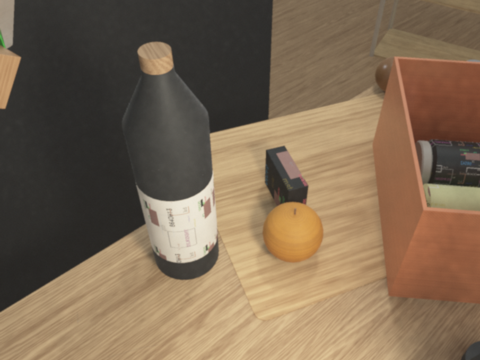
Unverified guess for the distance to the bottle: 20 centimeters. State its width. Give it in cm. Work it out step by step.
Distance from the camera ≈ 50.7 cm
Endpoints: (132, 170), (211, 151)
Span in the image = √((211 - 132)² + (170 - 151)²) = 81 px
Focal length ≈ 480 px
Actual span = distance from the camera · span in the image / focal length = 50.7 · 81 / 480 = 8.6 cm
